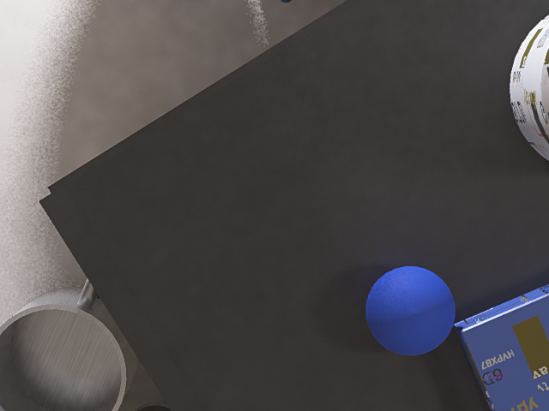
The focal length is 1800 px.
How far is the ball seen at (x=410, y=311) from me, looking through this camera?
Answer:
840 mm
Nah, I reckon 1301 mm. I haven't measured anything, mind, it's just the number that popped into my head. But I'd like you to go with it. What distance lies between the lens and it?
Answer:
840 mm
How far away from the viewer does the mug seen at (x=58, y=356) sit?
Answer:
1167 mm
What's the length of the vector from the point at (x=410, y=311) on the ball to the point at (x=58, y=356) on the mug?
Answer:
388 mm
